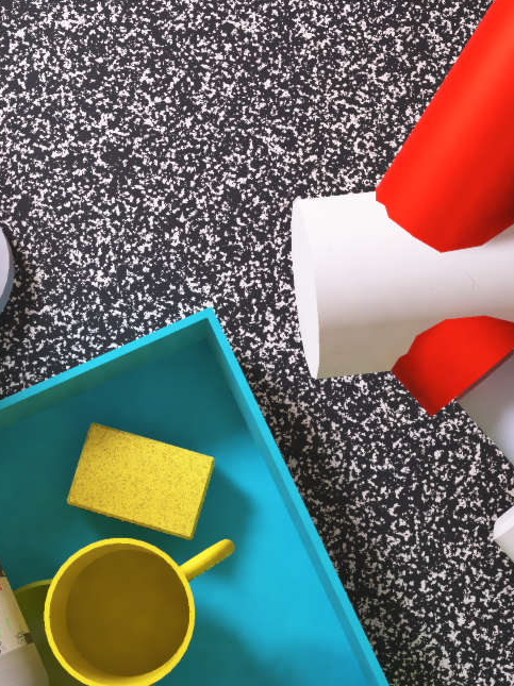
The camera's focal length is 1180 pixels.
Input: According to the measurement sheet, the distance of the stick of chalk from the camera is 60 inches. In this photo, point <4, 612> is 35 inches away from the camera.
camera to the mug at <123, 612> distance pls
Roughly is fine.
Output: 37 inches
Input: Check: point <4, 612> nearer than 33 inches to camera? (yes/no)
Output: no
